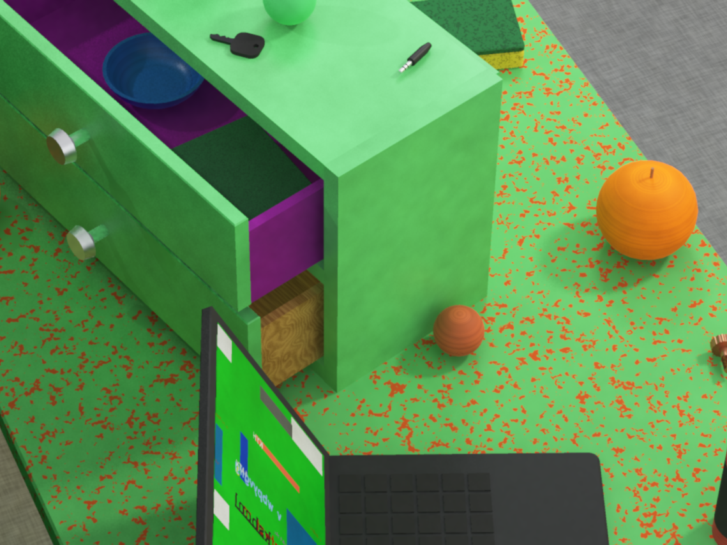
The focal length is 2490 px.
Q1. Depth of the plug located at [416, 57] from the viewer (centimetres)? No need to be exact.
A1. about 180 centimetres

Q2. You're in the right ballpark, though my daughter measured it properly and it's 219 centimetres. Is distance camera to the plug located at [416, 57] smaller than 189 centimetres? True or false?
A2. false

